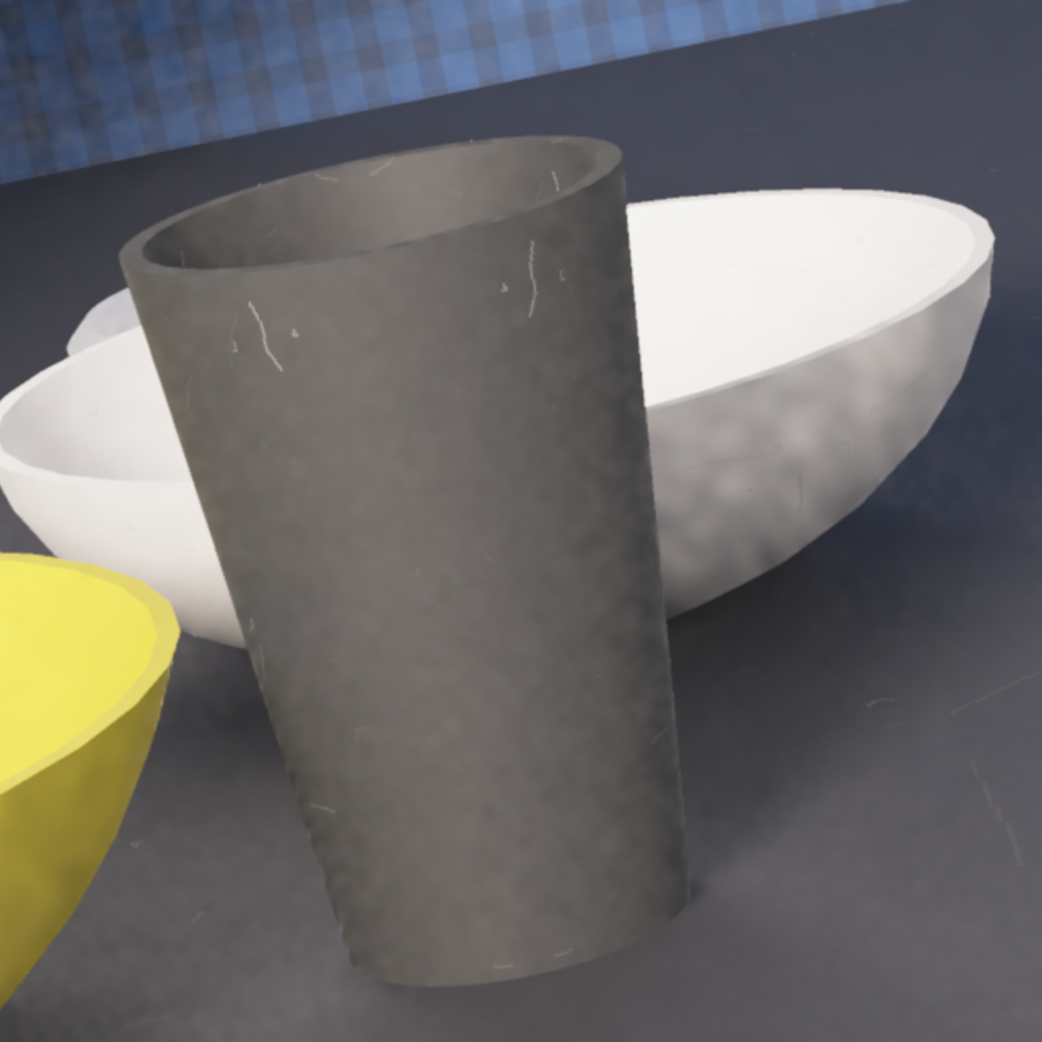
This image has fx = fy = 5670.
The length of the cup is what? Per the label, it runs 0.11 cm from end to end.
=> It looks closer to 0.113 m, so I'd double-check that 0.11 cm.
